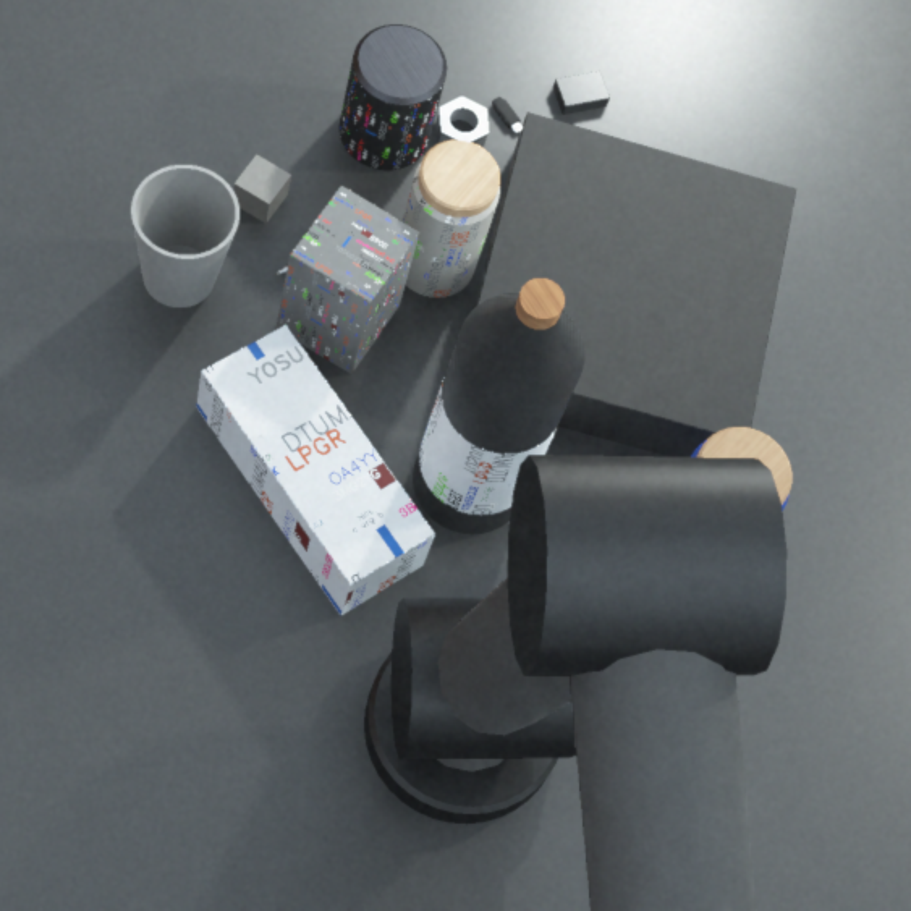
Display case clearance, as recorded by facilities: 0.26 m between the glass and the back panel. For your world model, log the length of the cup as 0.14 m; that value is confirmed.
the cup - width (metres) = 0.1
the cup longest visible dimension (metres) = 0.14
